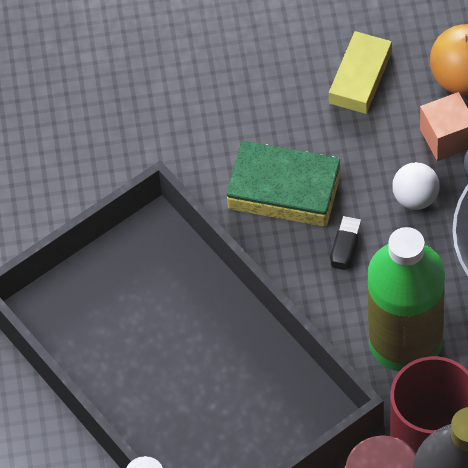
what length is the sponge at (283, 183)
approx. 0.1 metres
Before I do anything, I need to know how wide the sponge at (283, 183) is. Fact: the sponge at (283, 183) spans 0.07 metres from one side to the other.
0.07 metres
